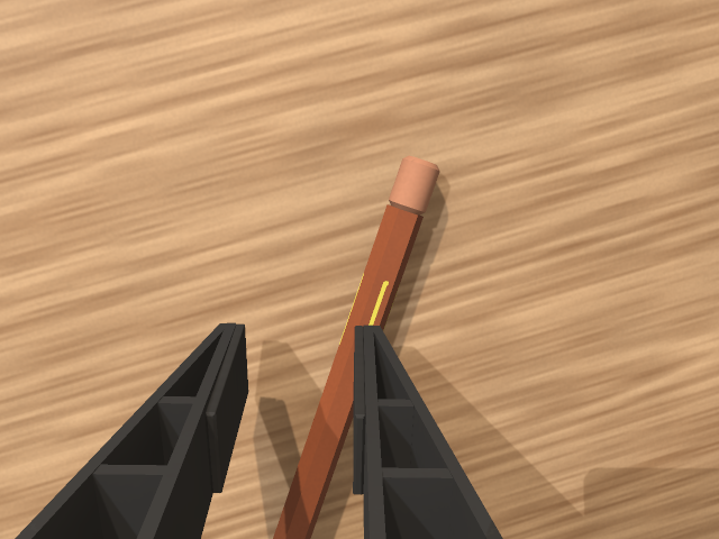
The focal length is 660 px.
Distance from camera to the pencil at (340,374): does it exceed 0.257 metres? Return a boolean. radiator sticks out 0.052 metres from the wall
False
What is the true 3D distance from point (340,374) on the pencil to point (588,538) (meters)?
0.079 metres
